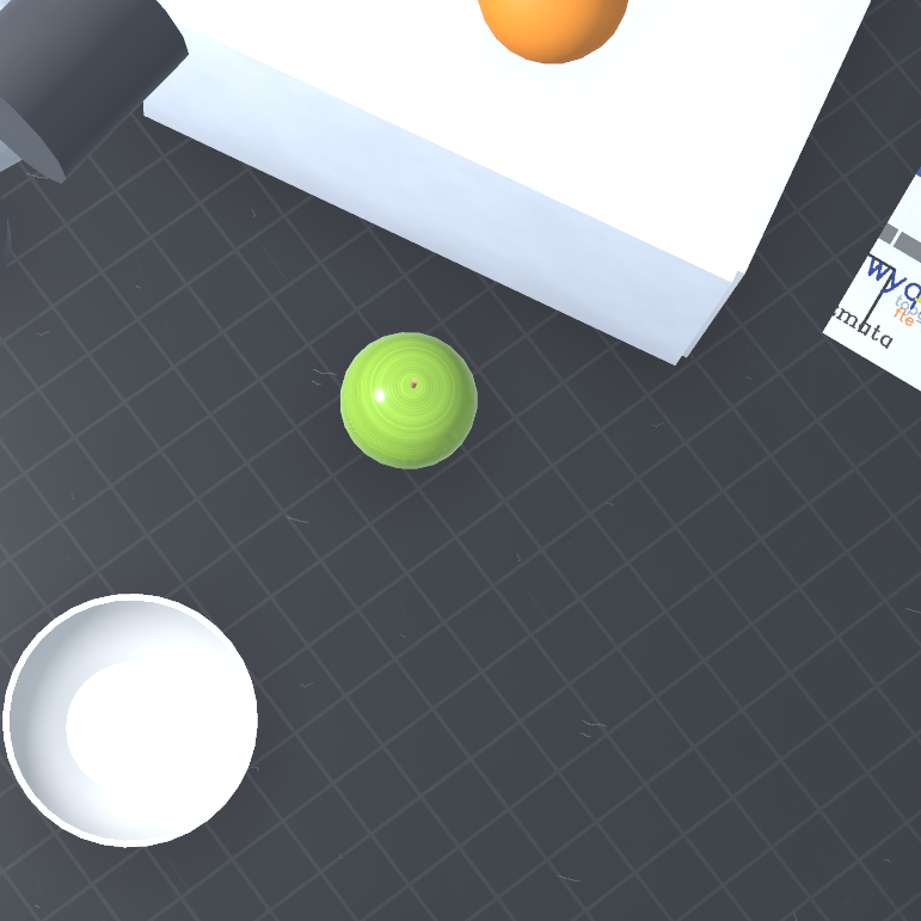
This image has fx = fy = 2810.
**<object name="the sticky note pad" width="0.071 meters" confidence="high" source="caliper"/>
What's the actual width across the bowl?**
about 0.12 meters

